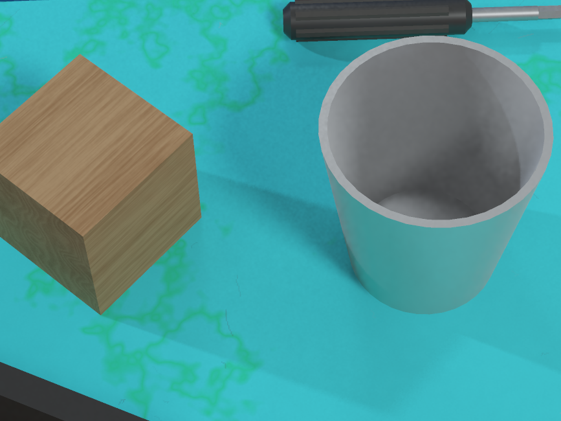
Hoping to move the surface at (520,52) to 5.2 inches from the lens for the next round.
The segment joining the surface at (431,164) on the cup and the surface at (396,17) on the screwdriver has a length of 3 inches.
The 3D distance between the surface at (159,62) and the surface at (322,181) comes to 3.5 inches.
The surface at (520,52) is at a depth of 26.5 inches.
